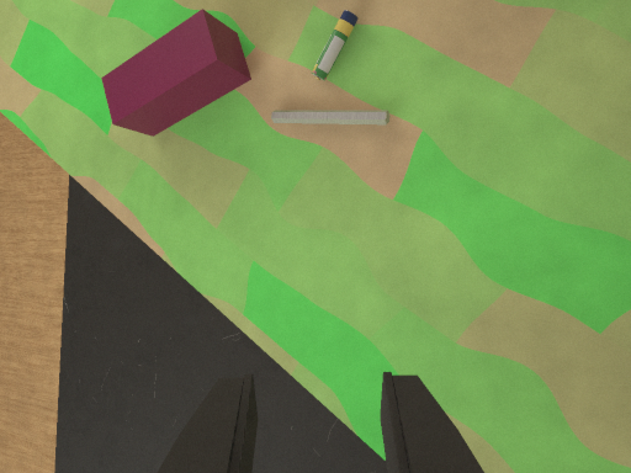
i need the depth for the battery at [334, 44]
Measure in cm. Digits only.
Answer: 31.8
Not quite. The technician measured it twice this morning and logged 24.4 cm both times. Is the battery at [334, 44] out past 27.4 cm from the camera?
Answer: No
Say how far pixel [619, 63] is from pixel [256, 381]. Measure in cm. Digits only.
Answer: 22.1
